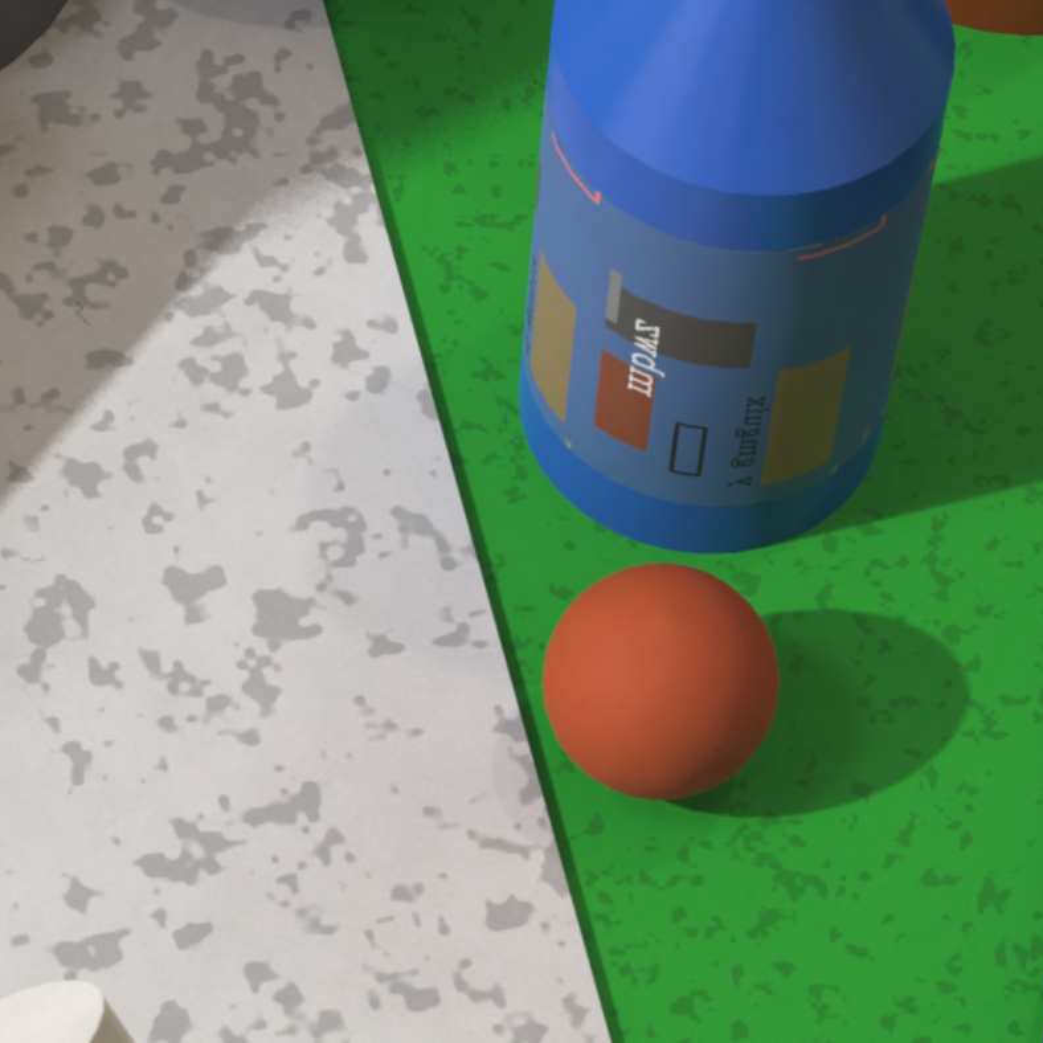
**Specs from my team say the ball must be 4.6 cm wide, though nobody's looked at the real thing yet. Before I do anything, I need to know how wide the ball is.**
Something like 3.9 cm.

